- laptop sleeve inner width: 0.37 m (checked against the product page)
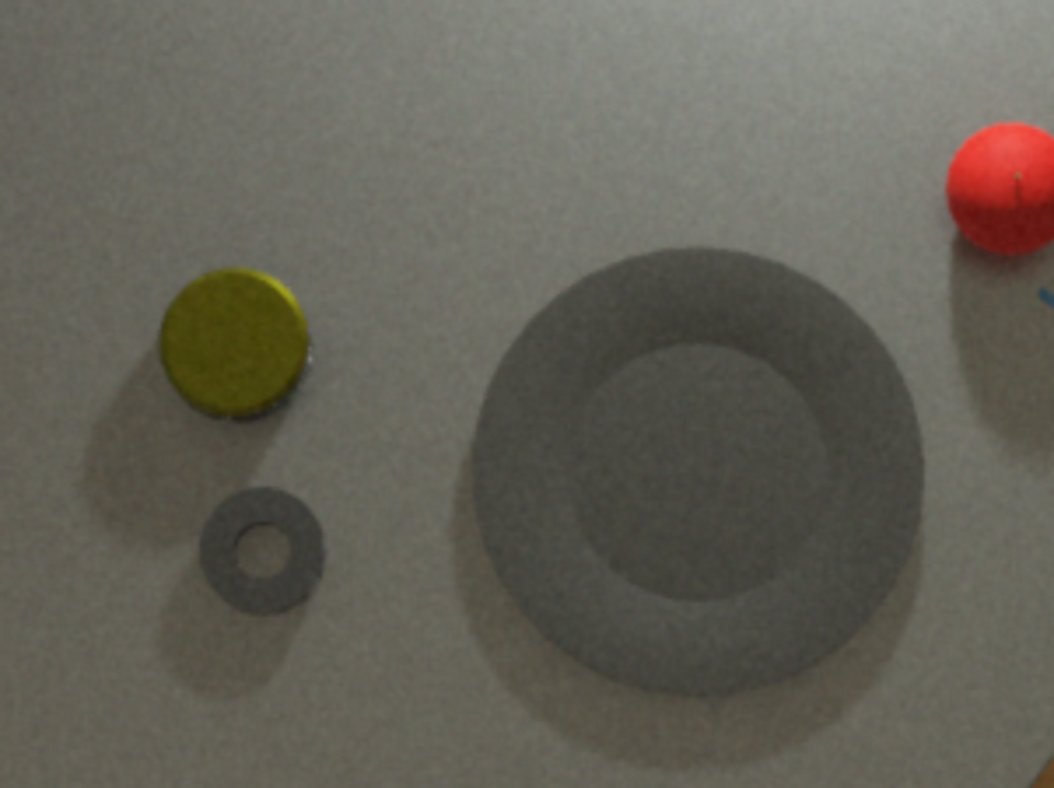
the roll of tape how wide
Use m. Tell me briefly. Probably around 0.07 m.
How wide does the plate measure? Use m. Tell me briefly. Approximately 0.25 m.
